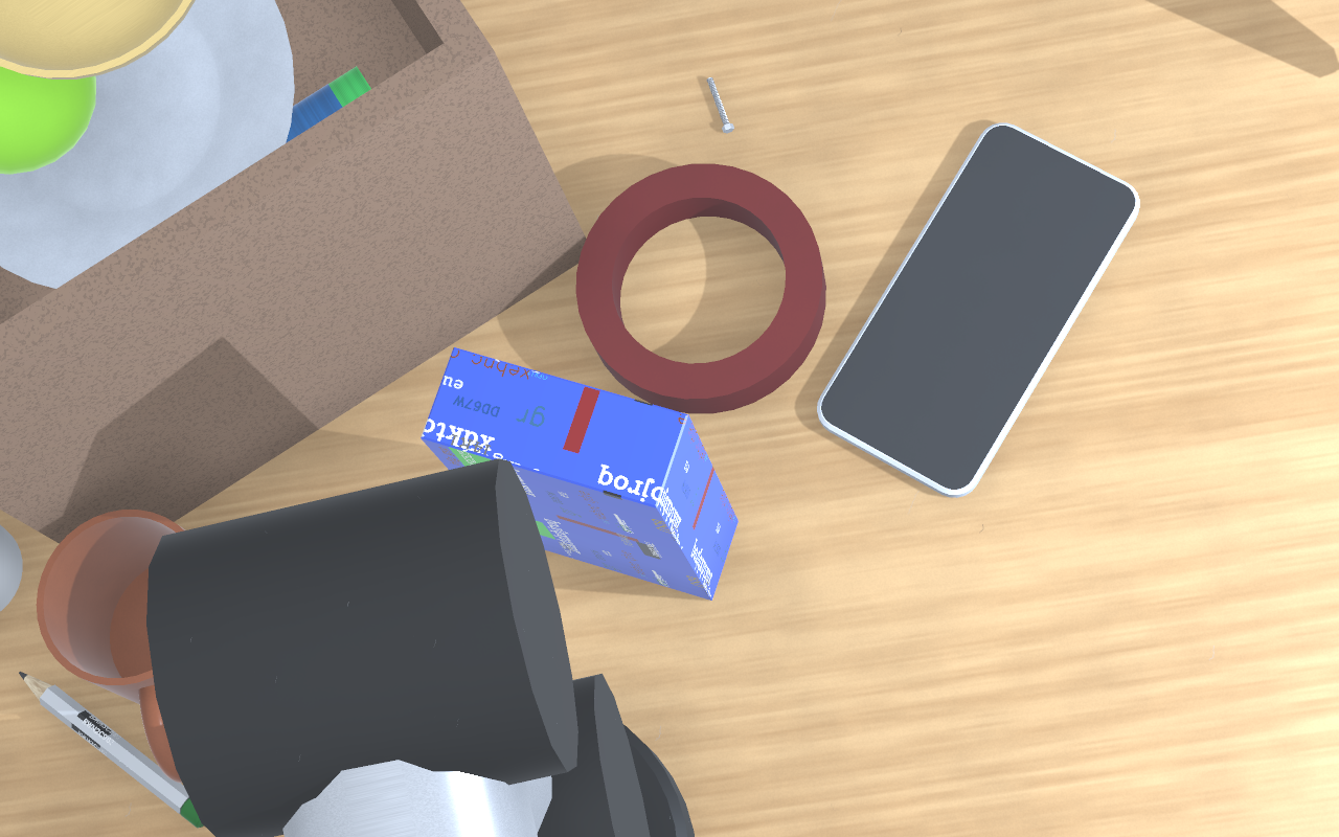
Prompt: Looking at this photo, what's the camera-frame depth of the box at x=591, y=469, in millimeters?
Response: 871 mm.

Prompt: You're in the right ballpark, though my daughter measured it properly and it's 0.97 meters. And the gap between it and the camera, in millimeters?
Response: 970 mm.

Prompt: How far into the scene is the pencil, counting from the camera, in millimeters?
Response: 1154 mm.

